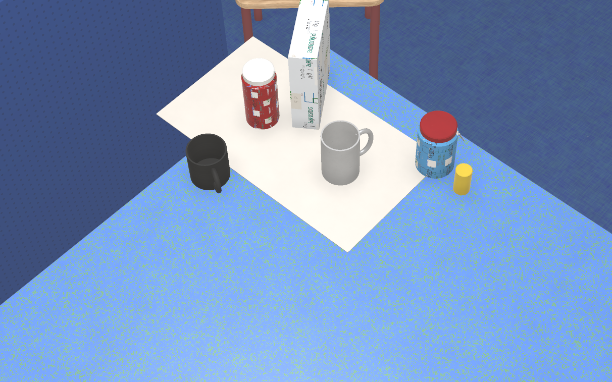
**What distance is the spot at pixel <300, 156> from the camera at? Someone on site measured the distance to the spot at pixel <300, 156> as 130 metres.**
I think there's been a mix-up: it looks like 2.2 metres, not 130 metres.

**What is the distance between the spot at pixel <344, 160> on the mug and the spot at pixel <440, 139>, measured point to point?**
about 0.2 metres

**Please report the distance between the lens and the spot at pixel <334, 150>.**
about 2.1 metres

